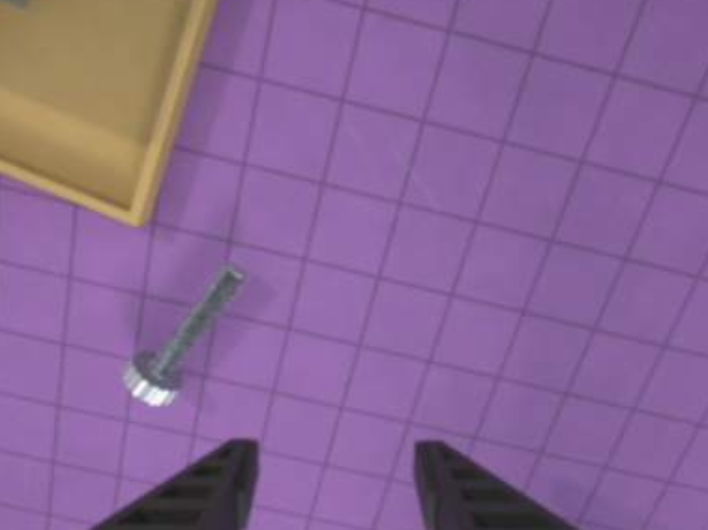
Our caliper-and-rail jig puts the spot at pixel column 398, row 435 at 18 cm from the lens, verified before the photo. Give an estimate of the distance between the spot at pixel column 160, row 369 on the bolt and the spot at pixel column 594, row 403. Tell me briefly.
Straight line: 14.2 cm.
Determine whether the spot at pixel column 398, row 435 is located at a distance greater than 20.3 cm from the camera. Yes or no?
no
